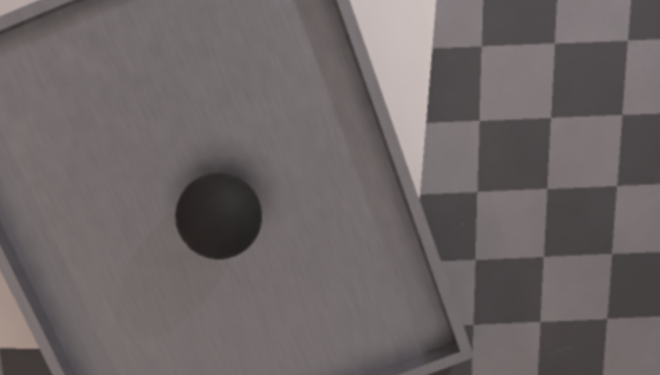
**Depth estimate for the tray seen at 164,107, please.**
Roughly 35.2 centimeters

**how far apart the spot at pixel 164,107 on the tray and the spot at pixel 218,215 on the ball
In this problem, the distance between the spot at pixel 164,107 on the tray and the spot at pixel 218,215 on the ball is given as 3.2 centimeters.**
3.2 centimeters

